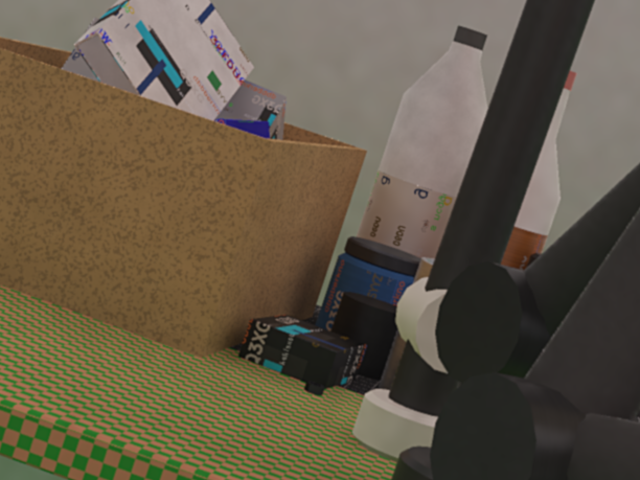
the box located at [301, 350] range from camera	1.34 m
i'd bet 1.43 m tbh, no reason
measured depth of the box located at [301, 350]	1.34 m
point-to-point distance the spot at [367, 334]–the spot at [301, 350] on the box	0.12 m
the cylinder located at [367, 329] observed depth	1.44 m
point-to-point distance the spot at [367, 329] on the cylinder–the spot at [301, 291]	0.16 m
